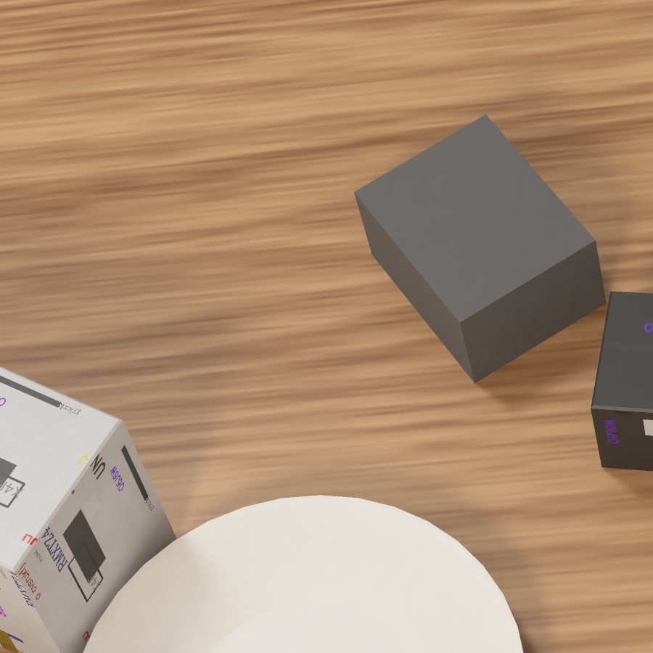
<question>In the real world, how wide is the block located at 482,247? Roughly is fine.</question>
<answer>0.06 m.</answer>
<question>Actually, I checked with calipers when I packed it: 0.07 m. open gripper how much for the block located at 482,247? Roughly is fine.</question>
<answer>0.07 m.</answer>
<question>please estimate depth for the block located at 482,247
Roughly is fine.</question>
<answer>0.99 m.</answer>
